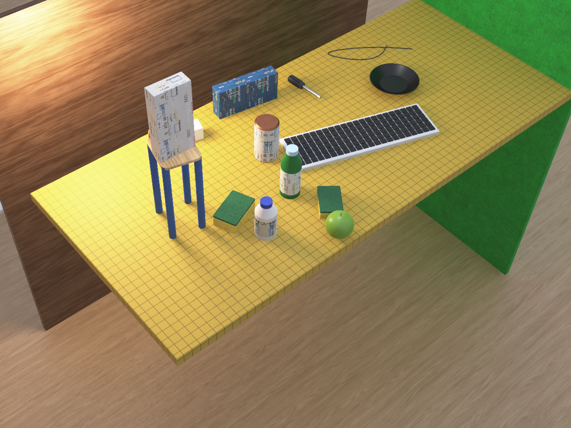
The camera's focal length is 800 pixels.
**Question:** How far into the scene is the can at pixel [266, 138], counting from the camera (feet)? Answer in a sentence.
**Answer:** Measured from the camera, the can at pixel [266, 138] is 7 ft away.

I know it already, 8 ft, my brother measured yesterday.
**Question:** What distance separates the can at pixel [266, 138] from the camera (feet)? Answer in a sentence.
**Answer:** The can at pixel [266, 138] is at a depth of 8 ft.

